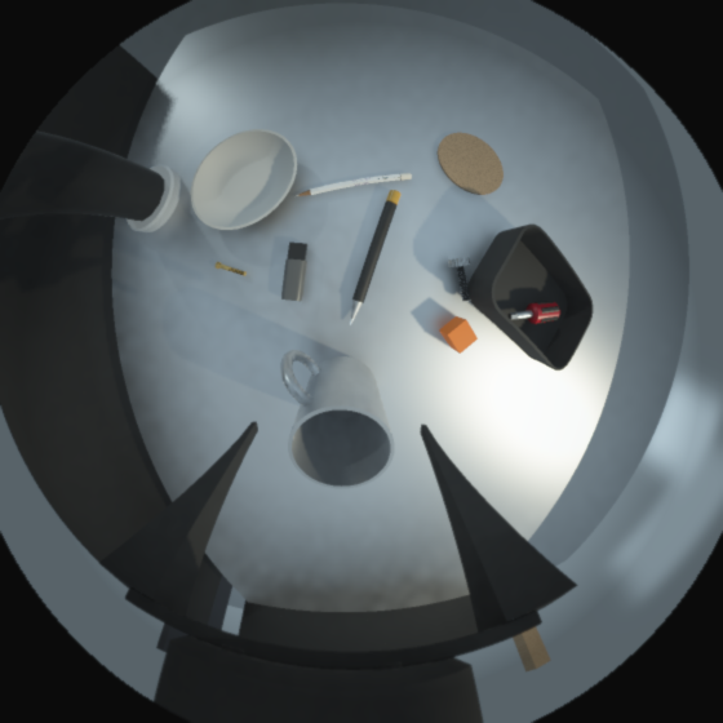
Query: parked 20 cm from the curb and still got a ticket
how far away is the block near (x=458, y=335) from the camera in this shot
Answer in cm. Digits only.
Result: 24.2
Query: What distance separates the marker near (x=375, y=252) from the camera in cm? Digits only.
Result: 22.6
